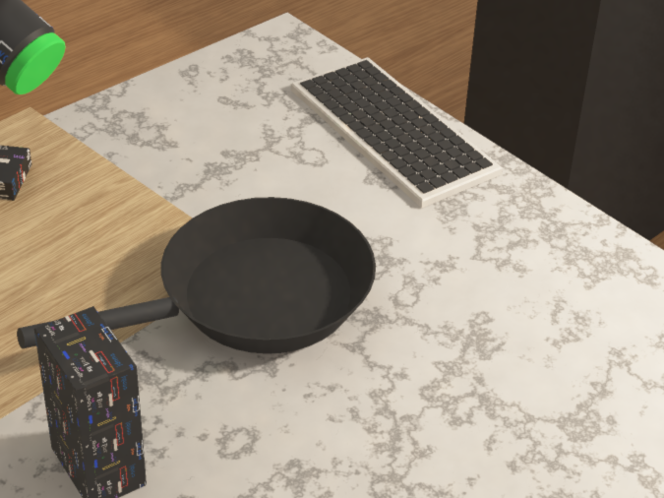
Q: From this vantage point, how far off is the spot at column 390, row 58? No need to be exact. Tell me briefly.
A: Somewhere near 343 cm.
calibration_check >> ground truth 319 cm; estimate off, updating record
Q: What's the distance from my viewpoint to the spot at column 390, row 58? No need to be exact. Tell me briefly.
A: No need to estimate: it's 319 cm.
